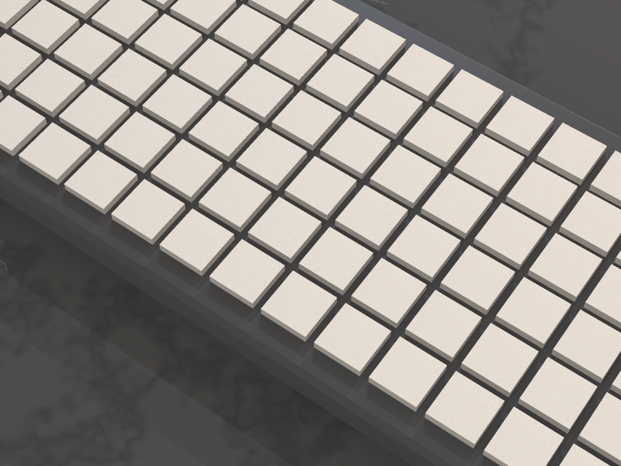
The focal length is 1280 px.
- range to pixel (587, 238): 388mm
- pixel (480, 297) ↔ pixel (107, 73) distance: 144mm
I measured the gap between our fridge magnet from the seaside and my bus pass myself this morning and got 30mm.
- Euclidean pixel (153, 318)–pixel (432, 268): 86mm
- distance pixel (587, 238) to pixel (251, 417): 114mm
